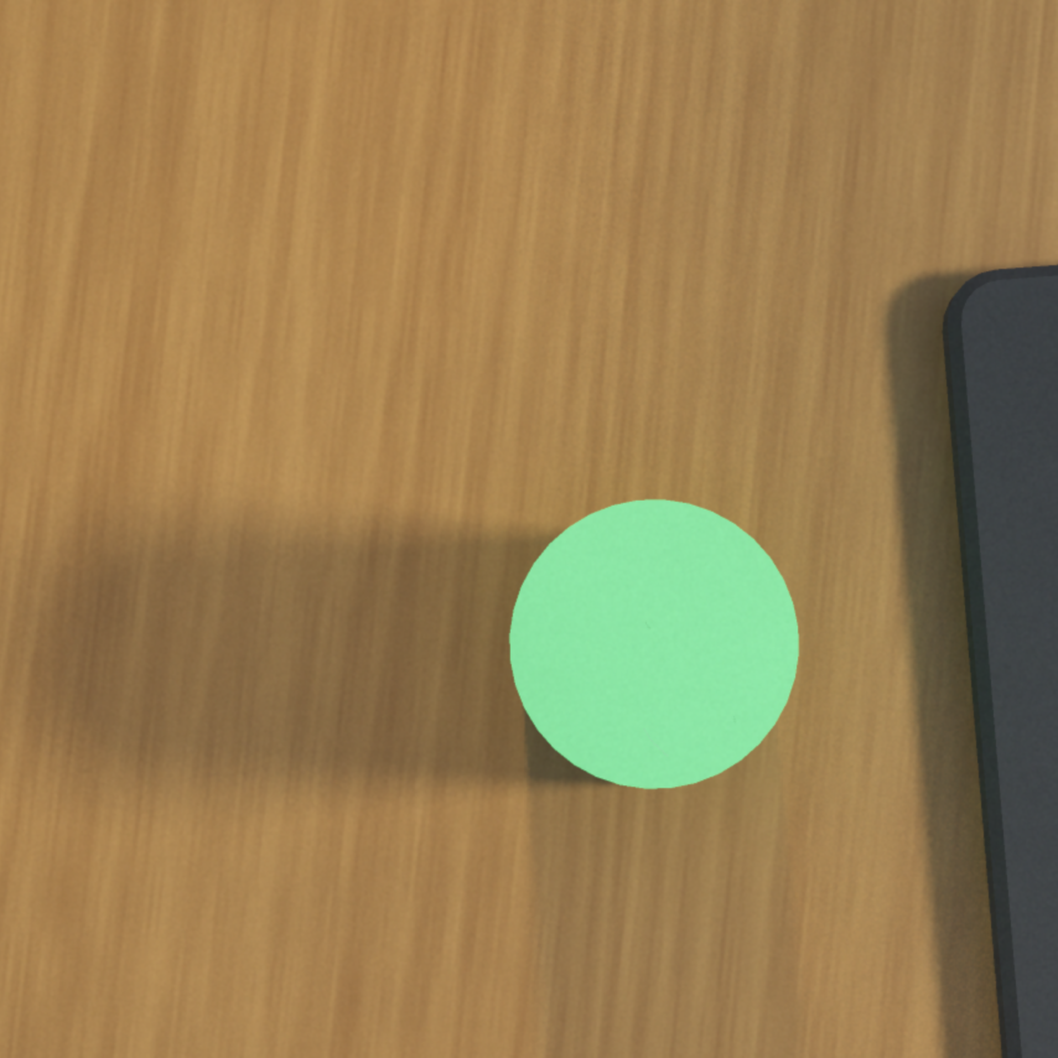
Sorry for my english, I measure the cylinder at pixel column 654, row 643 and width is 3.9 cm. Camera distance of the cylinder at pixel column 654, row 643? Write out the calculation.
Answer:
Actual size ≈ 3.9 cm (your figure)
Edges: (511, 643), (797, 643)
Size in pixels = 797 - 511 = 286 px
Focal length ≈ 3380 px
Depth = focal length × actual size / size in pixels = 3380 × 3.9 / 286 = 46.1 cm
